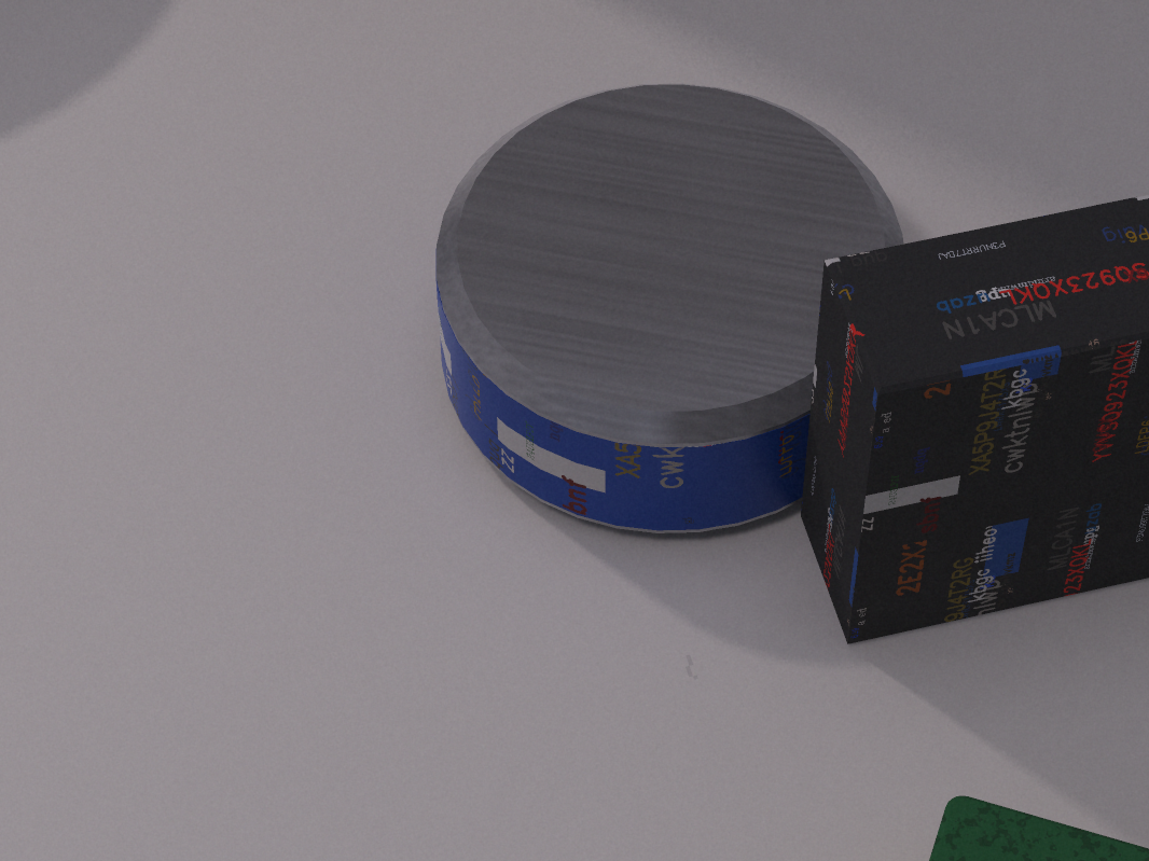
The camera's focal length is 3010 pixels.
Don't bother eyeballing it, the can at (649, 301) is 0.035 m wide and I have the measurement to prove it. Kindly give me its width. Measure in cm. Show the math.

Actual span ~ 3.5 cm (as stated)
Answer: 3.5 cm
